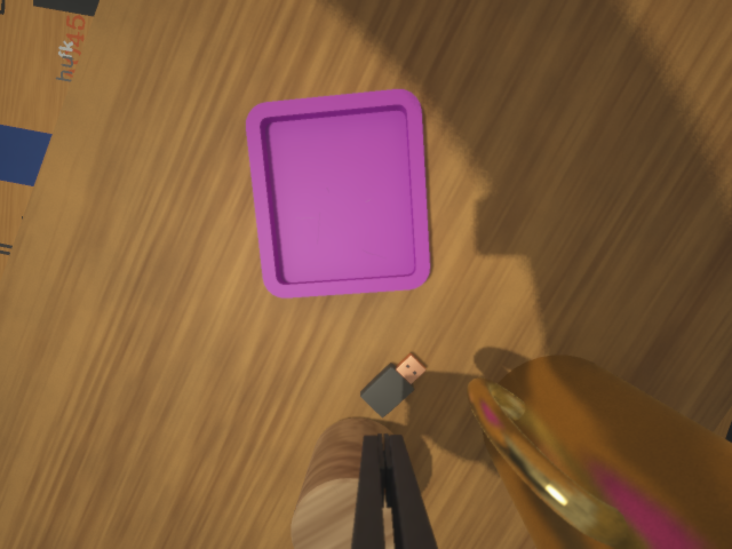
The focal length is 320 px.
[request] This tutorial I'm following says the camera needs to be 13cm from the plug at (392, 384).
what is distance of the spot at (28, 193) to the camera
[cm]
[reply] 18
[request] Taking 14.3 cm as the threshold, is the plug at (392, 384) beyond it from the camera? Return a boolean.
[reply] True
